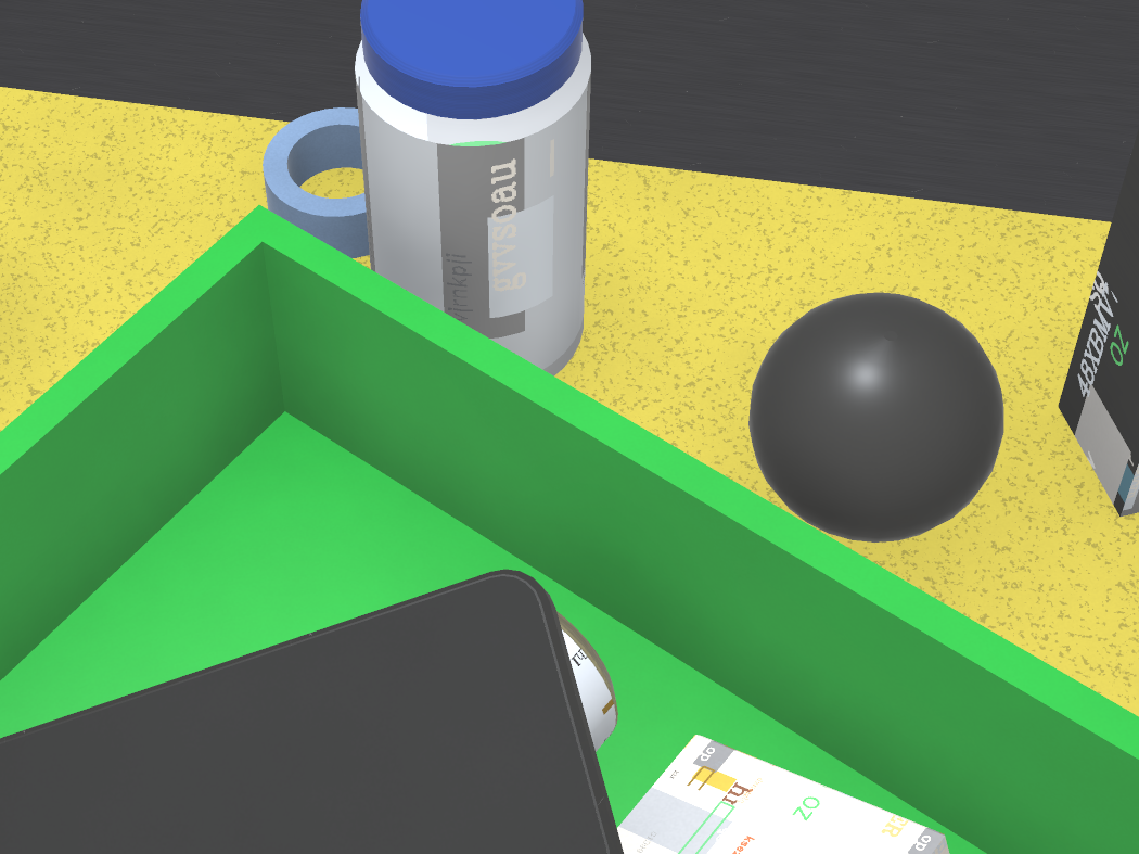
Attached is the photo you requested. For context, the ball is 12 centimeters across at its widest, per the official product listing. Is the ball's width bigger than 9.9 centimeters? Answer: yes
